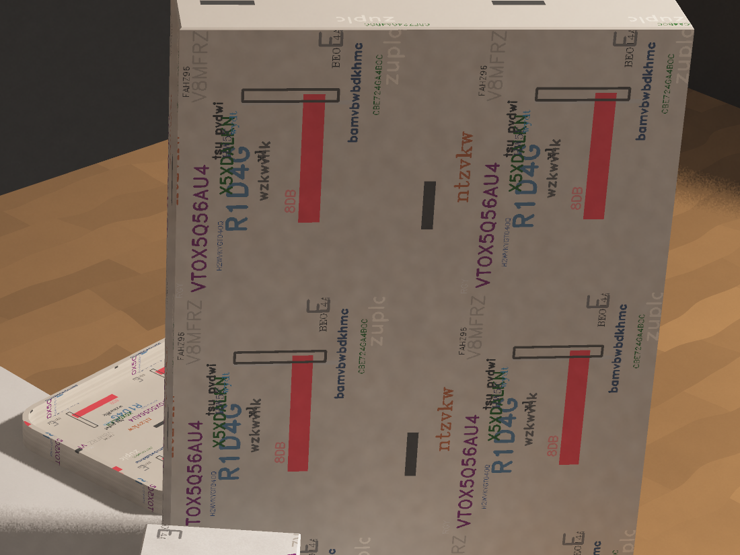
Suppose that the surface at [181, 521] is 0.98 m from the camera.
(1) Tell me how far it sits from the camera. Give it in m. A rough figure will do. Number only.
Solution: 0.98
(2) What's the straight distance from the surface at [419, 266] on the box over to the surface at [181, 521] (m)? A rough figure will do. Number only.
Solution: 0.14
